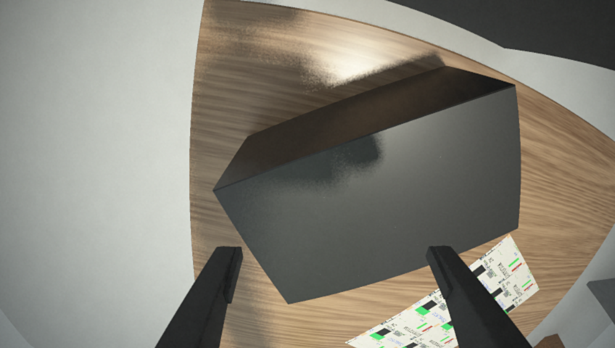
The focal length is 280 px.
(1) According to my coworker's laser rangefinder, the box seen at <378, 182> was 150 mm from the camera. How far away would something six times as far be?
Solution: 900 mm.
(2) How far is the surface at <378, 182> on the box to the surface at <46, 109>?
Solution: About 1362 mm.
